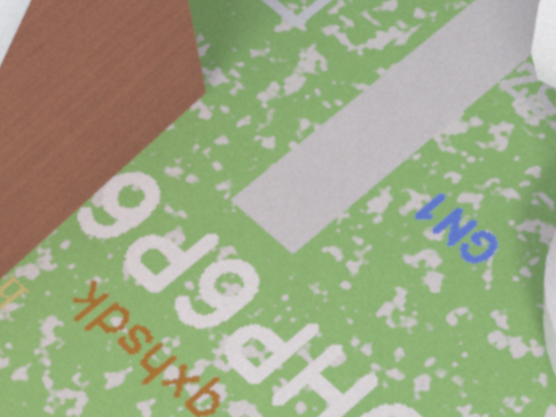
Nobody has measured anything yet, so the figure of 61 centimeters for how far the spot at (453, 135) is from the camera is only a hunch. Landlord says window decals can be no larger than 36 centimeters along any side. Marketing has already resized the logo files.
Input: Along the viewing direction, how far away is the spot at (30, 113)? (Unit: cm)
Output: 74.9 centimeters
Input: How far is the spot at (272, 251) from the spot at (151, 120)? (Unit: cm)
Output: 6.3 centimeters
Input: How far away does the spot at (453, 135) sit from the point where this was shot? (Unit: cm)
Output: 80.8 centimeters
